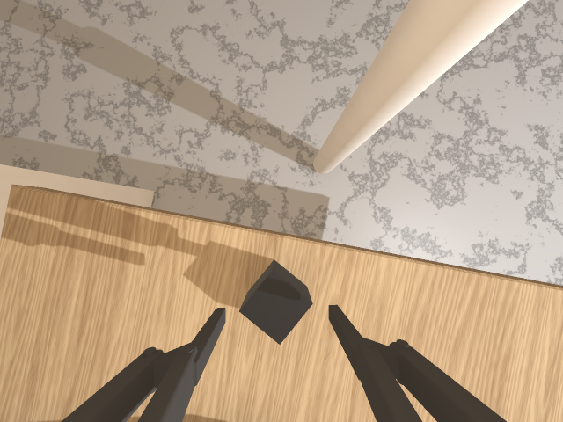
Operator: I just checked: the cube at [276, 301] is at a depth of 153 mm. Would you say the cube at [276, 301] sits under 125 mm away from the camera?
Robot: No
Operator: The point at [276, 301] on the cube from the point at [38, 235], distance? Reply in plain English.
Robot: It comes to 215 mm.
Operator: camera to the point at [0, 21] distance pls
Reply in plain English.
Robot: 985 mm.
